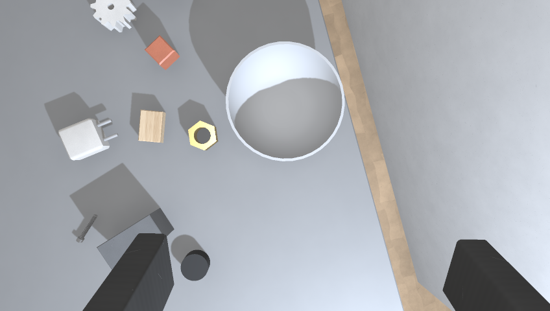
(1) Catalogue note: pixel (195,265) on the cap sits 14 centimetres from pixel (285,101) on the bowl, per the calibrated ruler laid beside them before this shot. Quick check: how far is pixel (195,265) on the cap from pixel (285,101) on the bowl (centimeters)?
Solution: 14 centimetres
